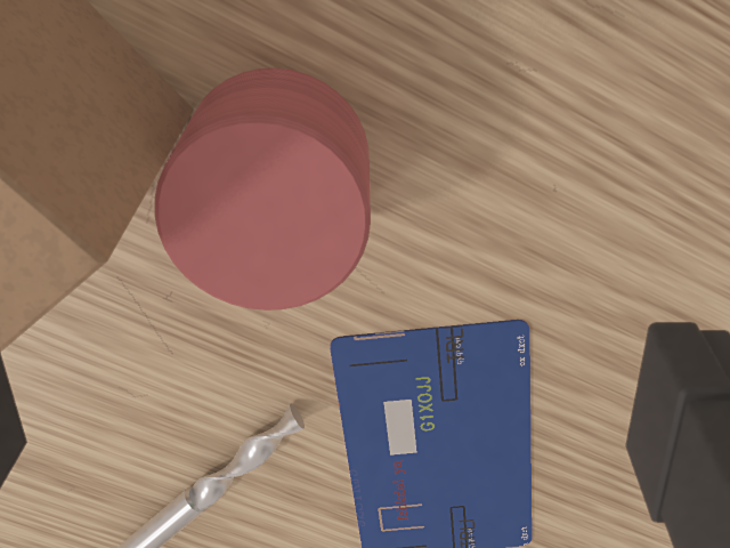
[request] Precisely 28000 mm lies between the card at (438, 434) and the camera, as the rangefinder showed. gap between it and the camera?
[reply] About 233 mm, going by the photo. Is 28000 mm a typo?
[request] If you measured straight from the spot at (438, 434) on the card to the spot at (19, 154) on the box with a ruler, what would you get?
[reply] 148 mm.
